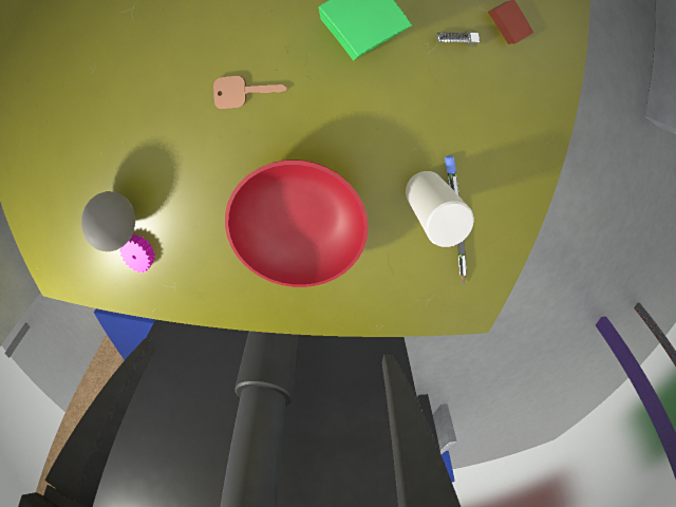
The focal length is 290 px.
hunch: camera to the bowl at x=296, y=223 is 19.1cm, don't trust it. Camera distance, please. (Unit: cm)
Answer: 24.2cm
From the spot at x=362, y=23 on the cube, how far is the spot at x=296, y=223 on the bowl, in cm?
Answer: 16.5cm
